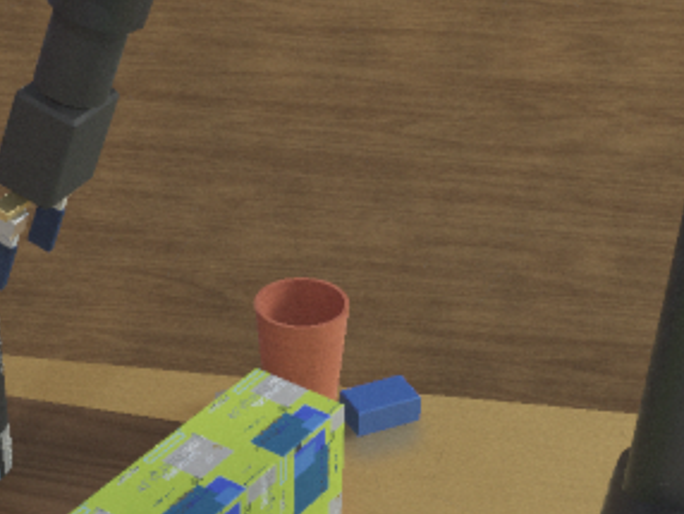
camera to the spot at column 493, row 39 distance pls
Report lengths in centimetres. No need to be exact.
roughly 151 centimetres
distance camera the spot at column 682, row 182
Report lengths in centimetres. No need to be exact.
roughly 156 centimetres
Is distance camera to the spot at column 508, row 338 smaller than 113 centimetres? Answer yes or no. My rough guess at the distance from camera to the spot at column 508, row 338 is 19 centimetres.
no
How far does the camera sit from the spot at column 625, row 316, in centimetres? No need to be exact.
roughly 164 centimetres
